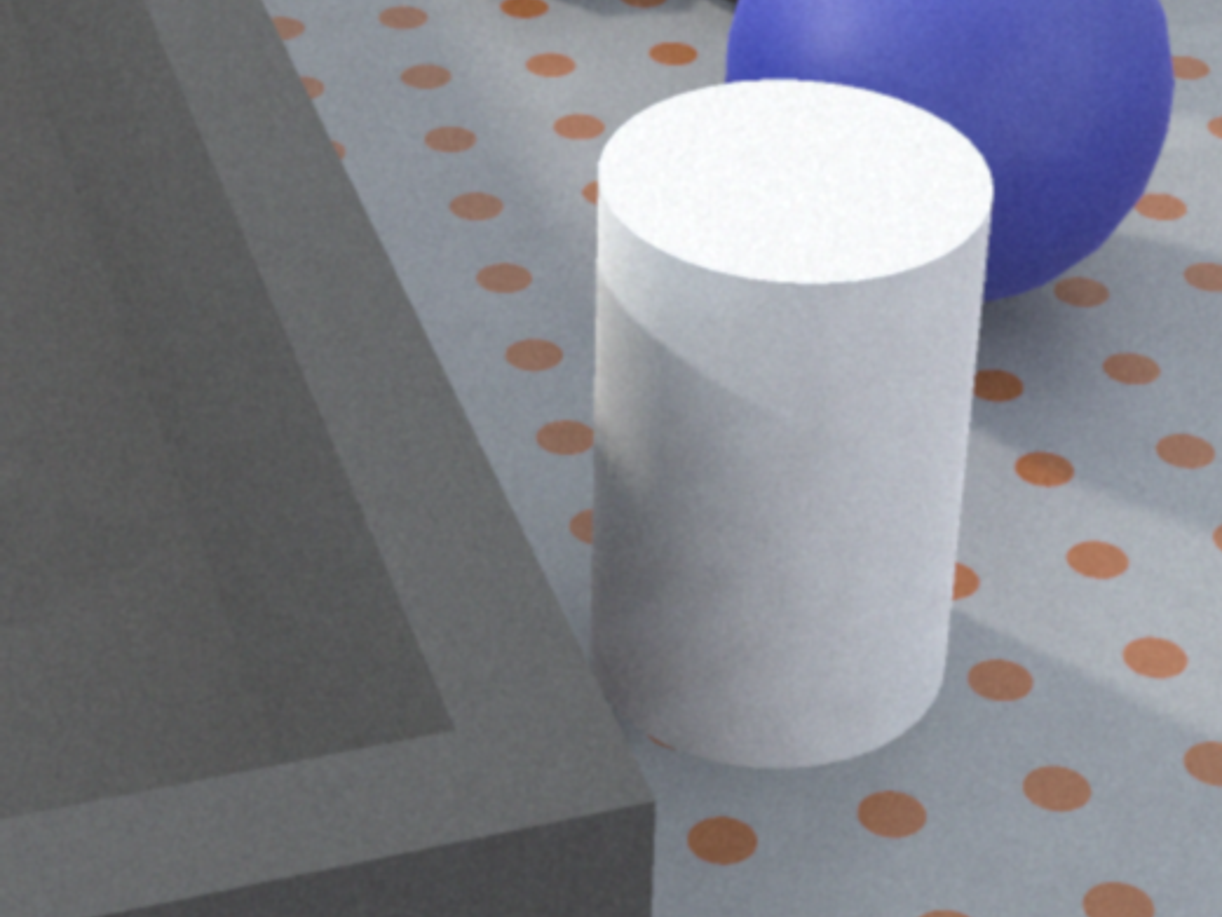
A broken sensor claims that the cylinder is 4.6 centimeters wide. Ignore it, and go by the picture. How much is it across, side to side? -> 4.4 centimeters
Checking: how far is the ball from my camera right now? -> 43.7 centimeters
